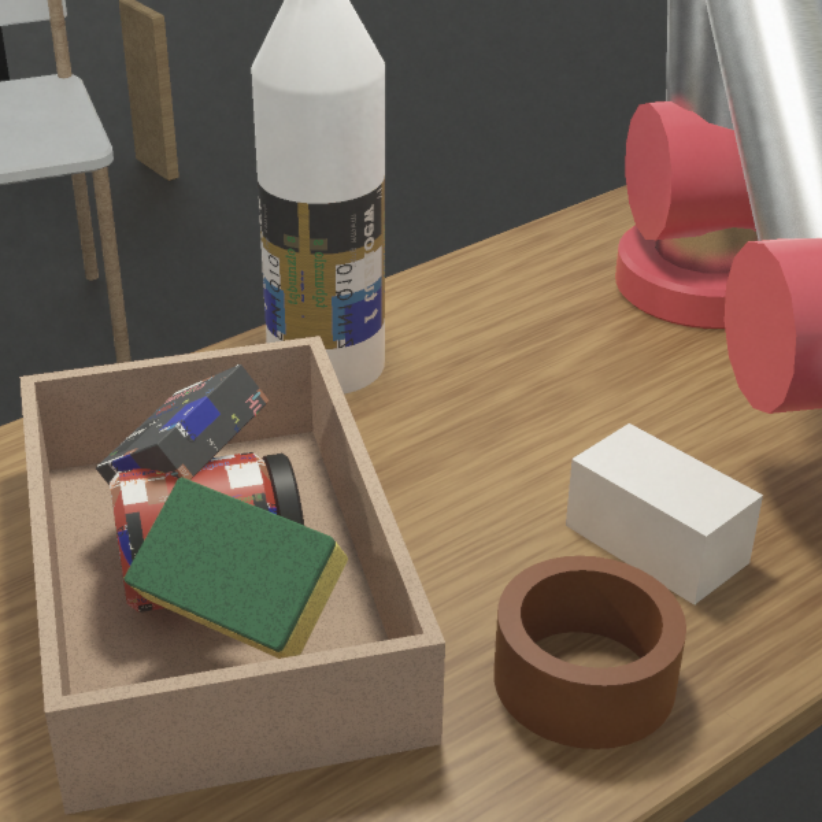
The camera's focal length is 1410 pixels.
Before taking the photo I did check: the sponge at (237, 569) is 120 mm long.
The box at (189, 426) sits 935 mm from the camera.
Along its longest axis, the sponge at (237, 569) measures 120 mm.
